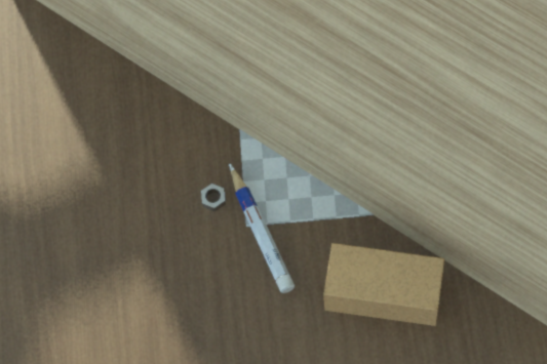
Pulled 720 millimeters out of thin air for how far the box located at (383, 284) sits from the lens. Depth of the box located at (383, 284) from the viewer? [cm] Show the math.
Physical size ≈ 7.7 cm
Edge pixels: (327, 276), (440, 292)
Apparent size = √((440 - 327)² + (292 - 276)²) = 114 px
Focal length ≈ 1660 px
Depth = focal length · physical size / apparent size = 1660 · 7.7 / 114 = 112.1 cm
